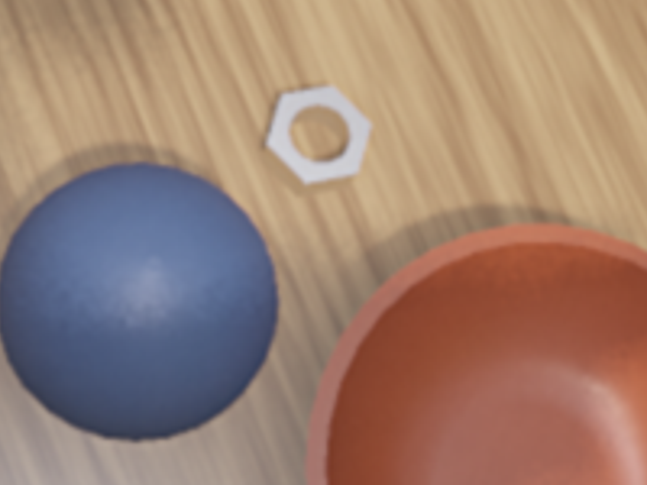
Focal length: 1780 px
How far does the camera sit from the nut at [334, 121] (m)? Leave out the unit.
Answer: 0.31
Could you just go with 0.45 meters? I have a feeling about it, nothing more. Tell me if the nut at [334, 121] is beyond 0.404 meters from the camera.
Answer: No.
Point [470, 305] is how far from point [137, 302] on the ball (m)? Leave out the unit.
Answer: 0.065
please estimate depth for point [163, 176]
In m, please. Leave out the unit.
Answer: 0.268
